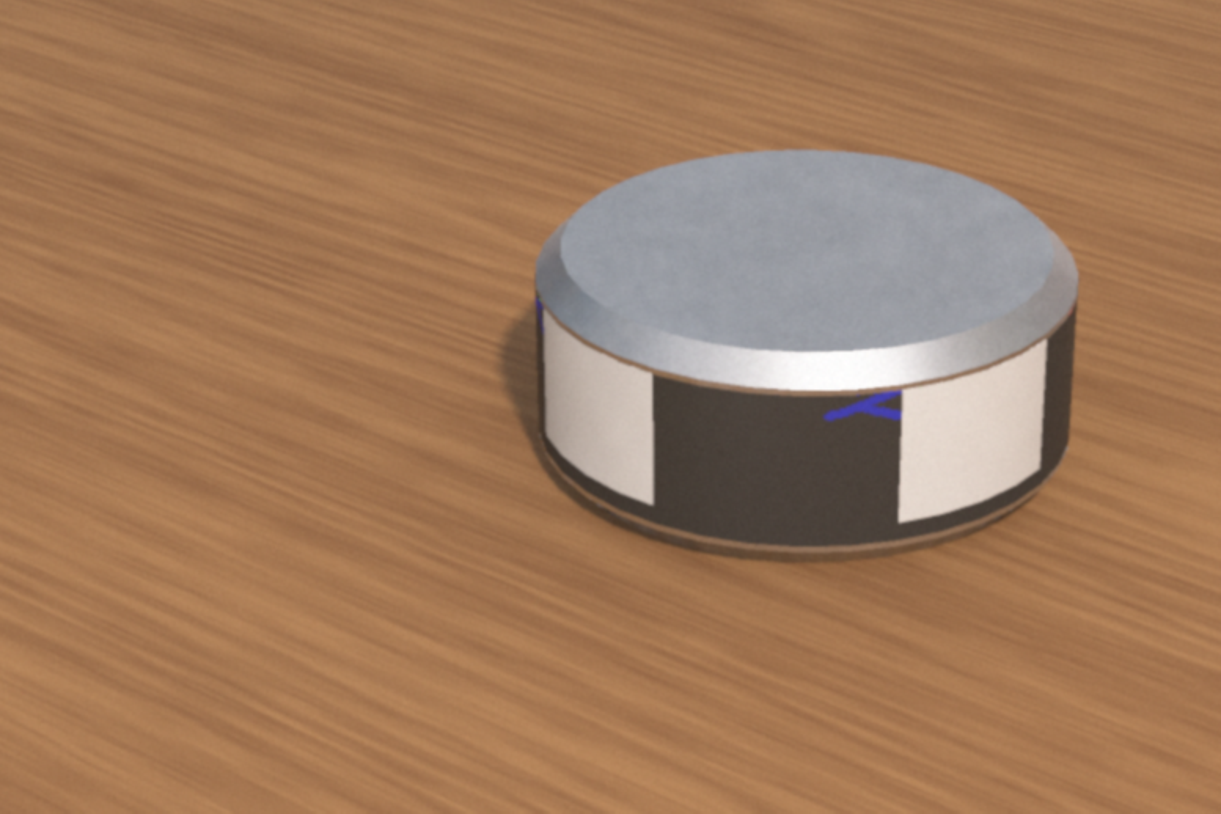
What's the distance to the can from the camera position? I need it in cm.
45.2 cm
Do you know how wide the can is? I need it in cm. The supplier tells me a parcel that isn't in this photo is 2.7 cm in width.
8.2 cm
